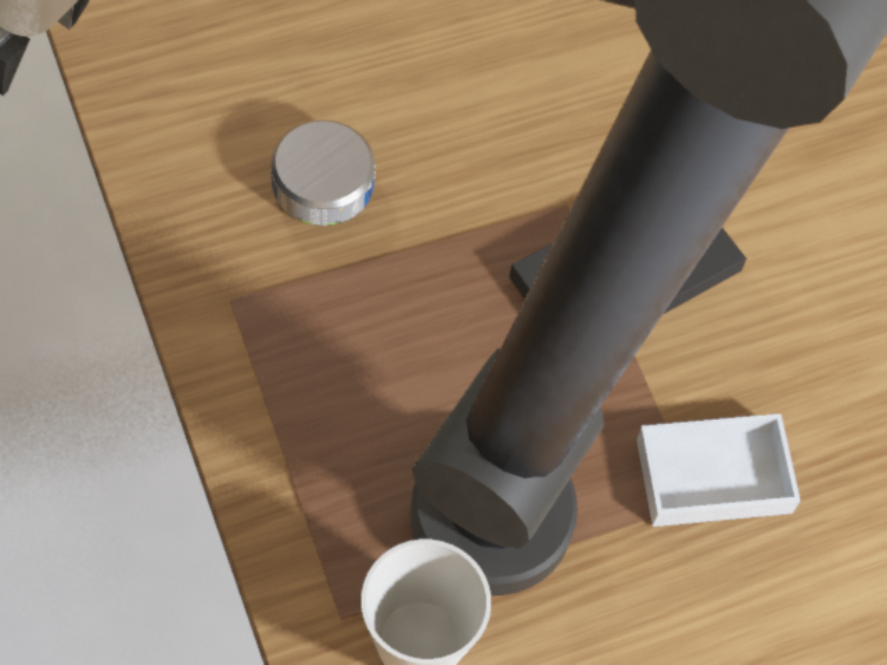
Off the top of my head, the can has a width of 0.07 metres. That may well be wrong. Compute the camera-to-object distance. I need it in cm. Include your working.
Physical size ≈ 8.3 cm
Edge pixels: (272, 173), (374, 173)
Size in the image = 374 − 272 = 102 px
Focal length ≈ 1880 px
Distance from the camera = focal length × physical size ÷ size in the image = 1880 × 8.3 ÷ 102 = 153.0 cm
